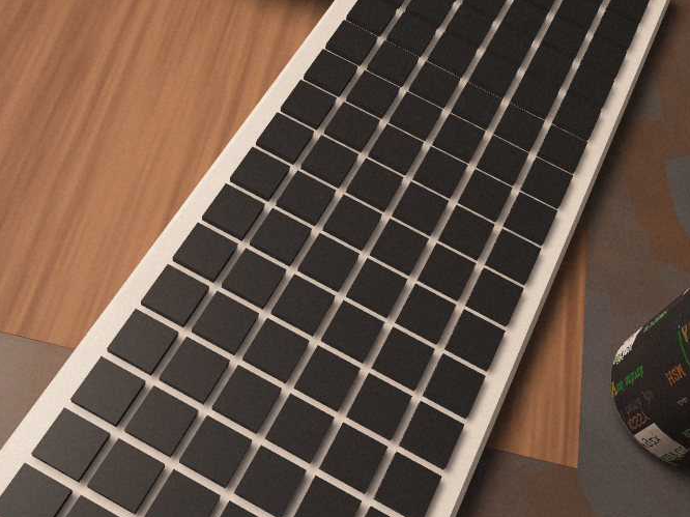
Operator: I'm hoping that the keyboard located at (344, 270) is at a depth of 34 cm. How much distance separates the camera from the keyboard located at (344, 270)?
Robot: Approx. 29.7 cm.
